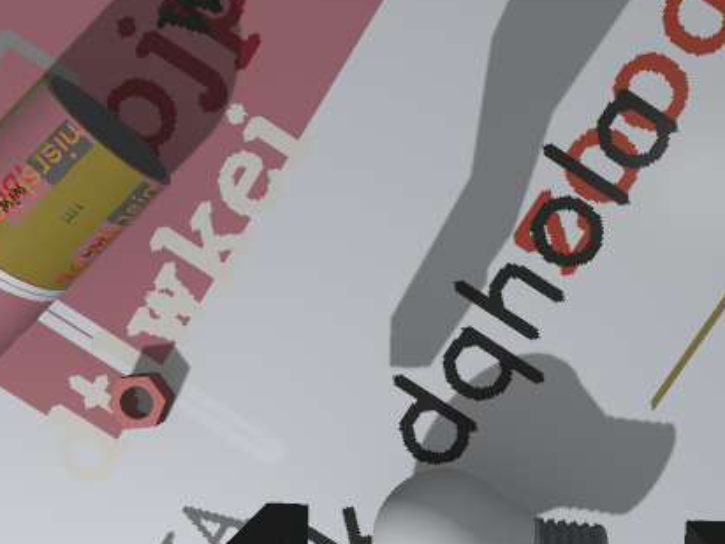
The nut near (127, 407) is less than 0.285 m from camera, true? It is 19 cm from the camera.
yes

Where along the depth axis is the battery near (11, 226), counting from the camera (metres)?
0.162 m

